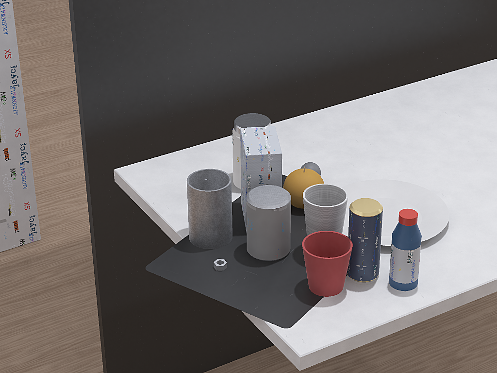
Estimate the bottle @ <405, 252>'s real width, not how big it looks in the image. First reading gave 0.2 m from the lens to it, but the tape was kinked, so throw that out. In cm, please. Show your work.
Depth ≈ 183.8 cm
Opposite edges: (391, 248), (420, 250)
Size in pixels = √((420 - 391)² + (250 - 248)²) = 29 px
Focal length ≈ 1160 px
True size = depth × size in pixels / focal length = 183.8 × 29 / 1160 = 4.6 cm
